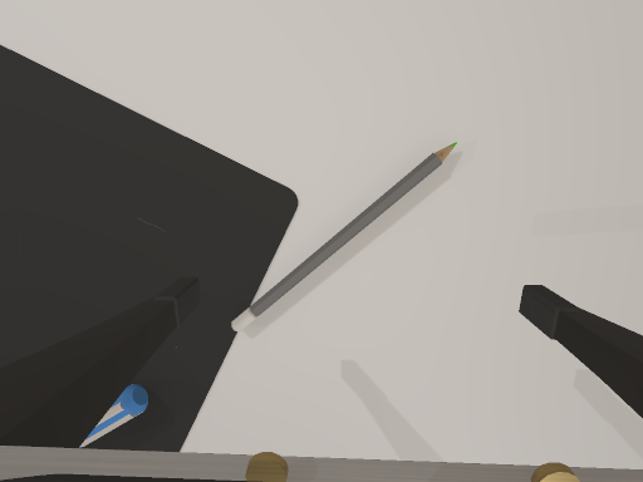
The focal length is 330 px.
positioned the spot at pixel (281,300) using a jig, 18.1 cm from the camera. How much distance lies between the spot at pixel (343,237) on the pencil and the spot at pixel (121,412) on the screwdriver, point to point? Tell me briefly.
Straight line: 15.3 cm.

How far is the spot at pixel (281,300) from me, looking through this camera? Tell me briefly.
The depth is 18.1 cm.

